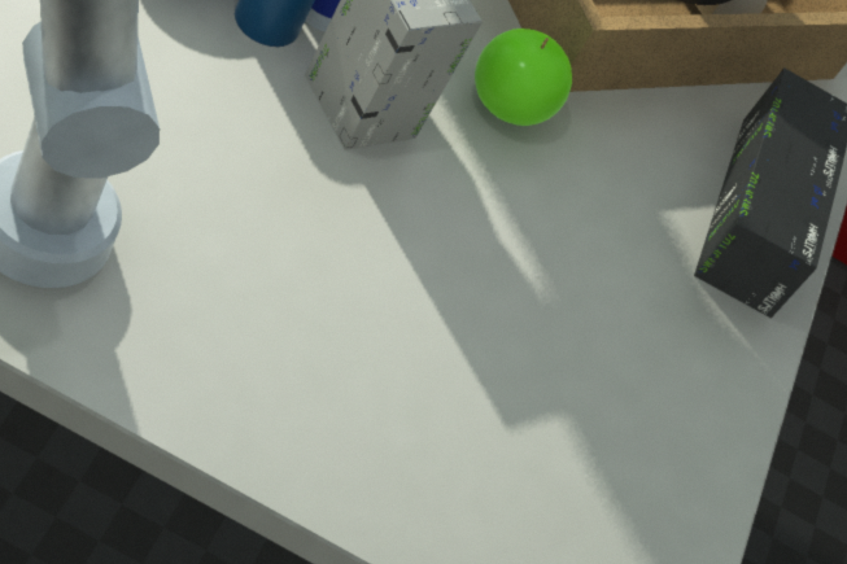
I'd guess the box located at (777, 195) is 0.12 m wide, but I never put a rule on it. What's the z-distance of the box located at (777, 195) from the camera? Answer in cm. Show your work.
Actual size ≈ 9.0 cm
Endpoints: (725, 176), (830, 209)
Size in pixels = √((830 − 725)² + (209 − 176)²) = 110 px
Focal length ≈ 1790 px
Distance from the camera = focal length × actual size ÷ size in pixels = 1790 × 9.0 ÷ 110 = 146.5 cm
